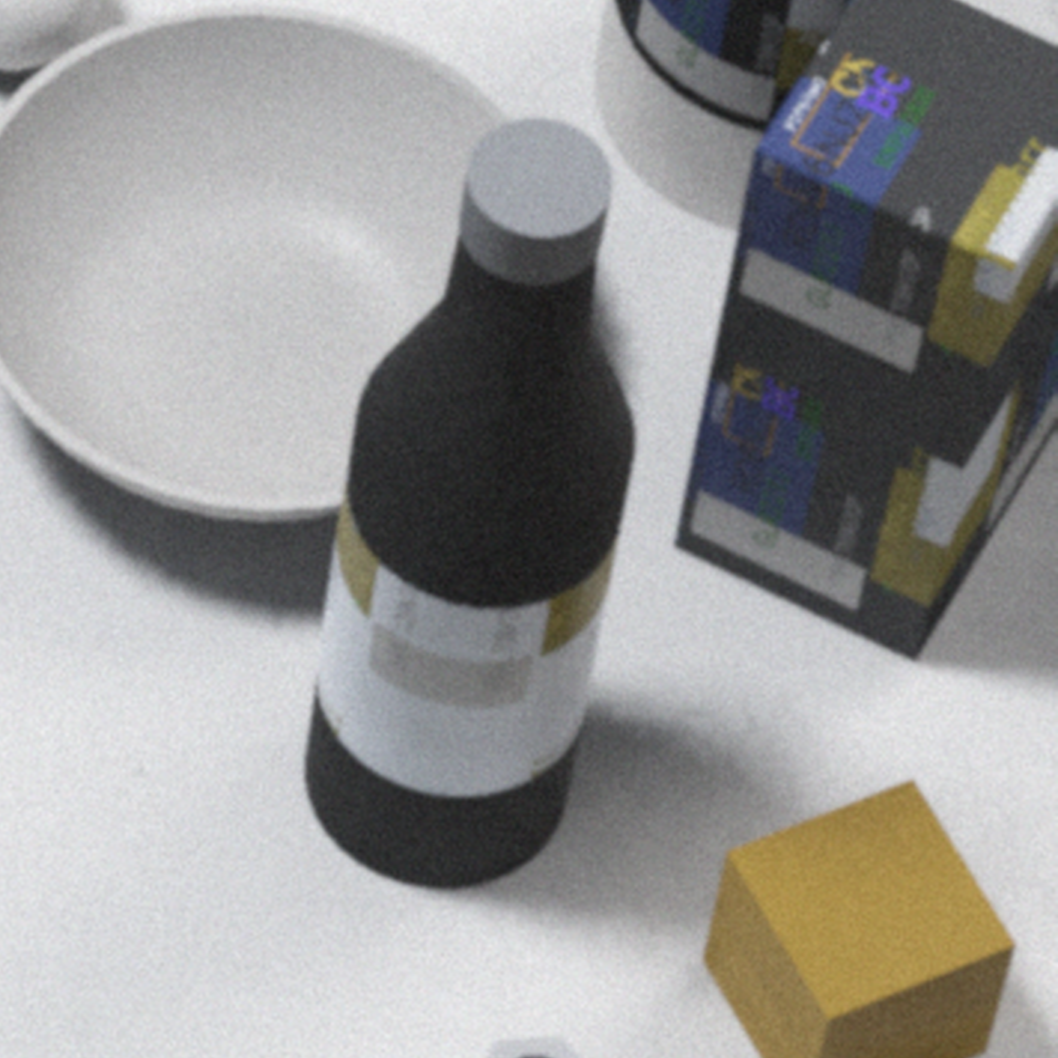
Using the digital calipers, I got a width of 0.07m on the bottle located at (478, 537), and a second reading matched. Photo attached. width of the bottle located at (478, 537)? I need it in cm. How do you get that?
Real size = 7.0 cm (your figure)
Answer: 7.0 cm
